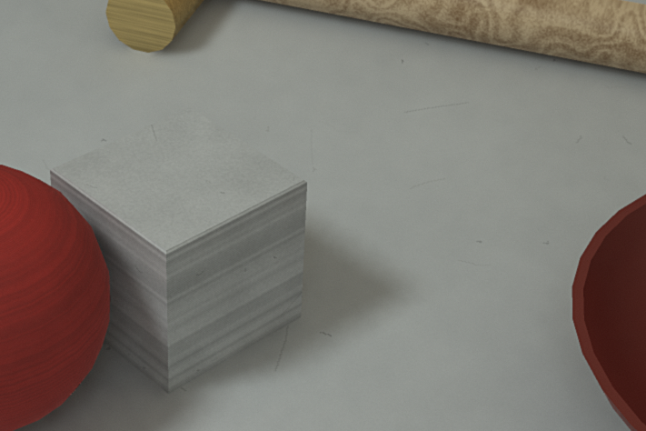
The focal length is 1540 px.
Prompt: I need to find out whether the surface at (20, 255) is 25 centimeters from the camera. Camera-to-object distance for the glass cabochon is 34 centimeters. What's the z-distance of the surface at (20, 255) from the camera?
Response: 36.8 centimeters

